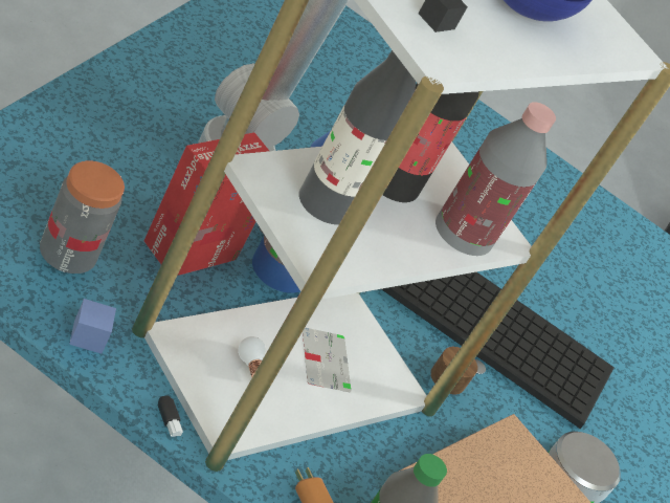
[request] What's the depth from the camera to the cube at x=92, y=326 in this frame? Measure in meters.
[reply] 1.5 m
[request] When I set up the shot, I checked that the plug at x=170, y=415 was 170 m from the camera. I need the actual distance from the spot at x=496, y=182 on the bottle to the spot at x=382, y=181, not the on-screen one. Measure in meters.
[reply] 0.21 m
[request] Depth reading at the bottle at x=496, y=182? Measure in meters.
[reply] 1.39 m
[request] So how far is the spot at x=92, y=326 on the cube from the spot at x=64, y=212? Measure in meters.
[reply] 0.13 m
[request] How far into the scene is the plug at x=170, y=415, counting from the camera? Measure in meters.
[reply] I think there's been a mix-up: it looks like 1.49 m, not 170 m.
